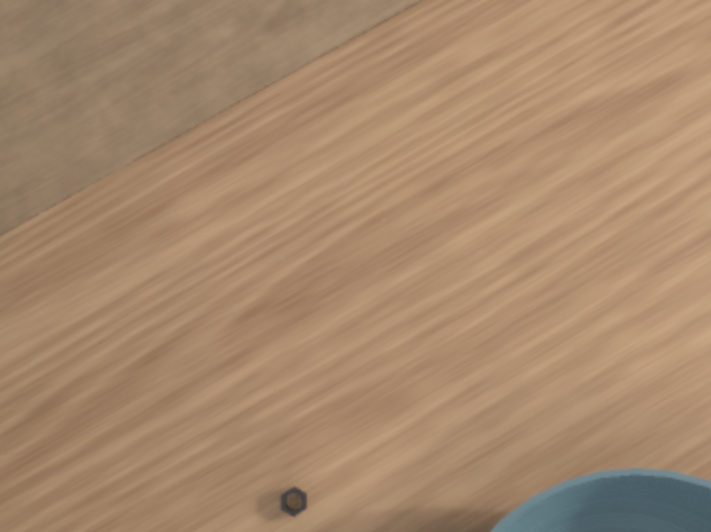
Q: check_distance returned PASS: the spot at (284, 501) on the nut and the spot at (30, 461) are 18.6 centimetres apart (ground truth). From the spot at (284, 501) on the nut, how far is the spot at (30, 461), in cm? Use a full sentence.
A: A string stretched from the spot at (284, 501) on the nut to the spot at (30, 461) would measure 18.6 centimetres.
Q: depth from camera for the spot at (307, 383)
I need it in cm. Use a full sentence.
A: The distance from the camera to the spot at (307, 383) is 56.9 centimetres.
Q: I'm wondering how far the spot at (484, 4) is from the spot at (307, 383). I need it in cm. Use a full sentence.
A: As the crow flies, the spot at (307, 383) to the spot at (484, 4) is 32 centimetres.
